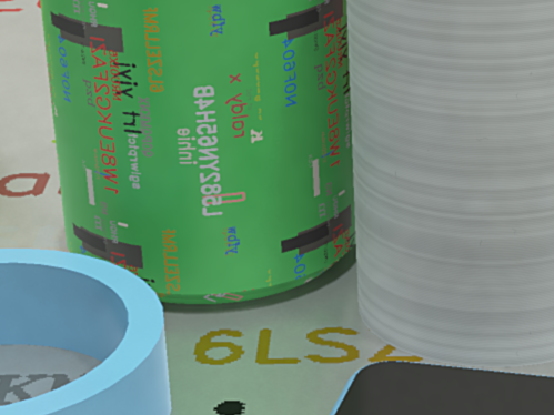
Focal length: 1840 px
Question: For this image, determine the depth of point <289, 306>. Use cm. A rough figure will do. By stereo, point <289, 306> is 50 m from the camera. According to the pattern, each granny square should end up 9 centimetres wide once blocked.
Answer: I think there's been a mix-up: it looks like 50 centimetres, not 50 m.

